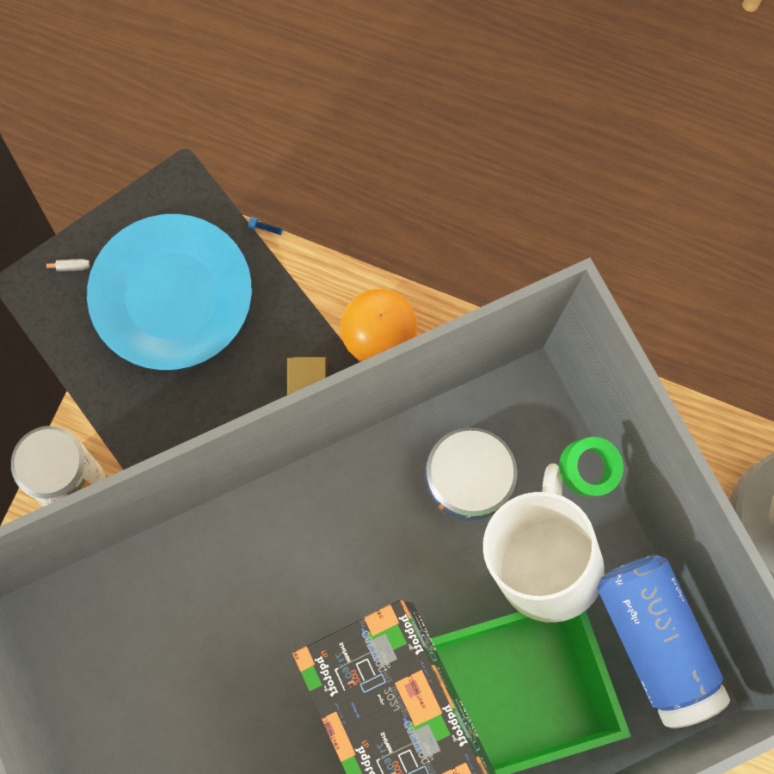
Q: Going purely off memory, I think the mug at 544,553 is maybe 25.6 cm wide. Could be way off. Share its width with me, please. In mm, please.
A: 99 mm
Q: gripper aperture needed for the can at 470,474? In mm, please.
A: 85 mm
